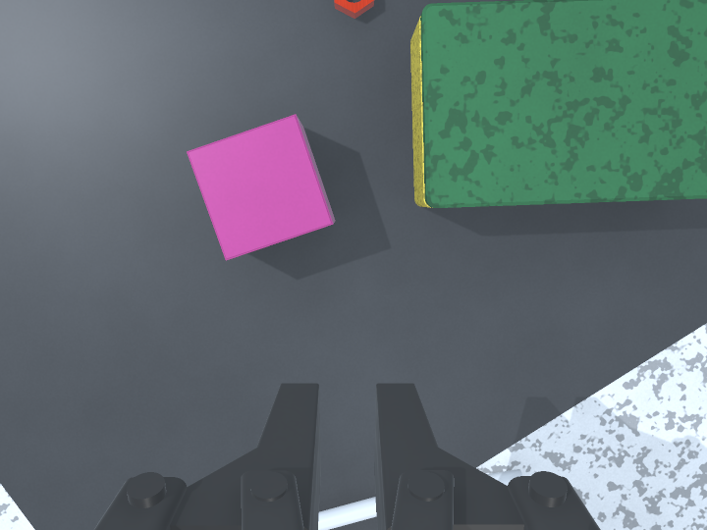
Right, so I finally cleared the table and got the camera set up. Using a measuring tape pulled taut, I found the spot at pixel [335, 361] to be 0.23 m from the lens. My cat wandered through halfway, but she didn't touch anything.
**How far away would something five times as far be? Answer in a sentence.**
That would be 1.15 m.

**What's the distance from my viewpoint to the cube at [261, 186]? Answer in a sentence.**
That's 0.19 m.

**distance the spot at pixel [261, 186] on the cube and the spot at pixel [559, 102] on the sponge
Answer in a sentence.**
It comes to 0.09 m.

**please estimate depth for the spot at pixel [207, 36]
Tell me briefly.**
0.22 m from the camera.

